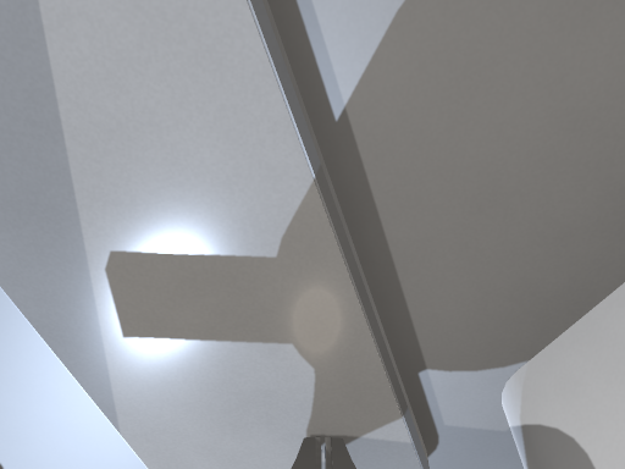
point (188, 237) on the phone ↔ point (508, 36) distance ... 6.7 centimetres
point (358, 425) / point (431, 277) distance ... 4.3 centimetres
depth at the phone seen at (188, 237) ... 10.1 centimetres
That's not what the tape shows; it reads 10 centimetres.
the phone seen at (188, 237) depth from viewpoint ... 10 centimetres
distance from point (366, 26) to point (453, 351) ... 7.7 centimetres
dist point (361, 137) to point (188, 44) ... 3.4 centimetres
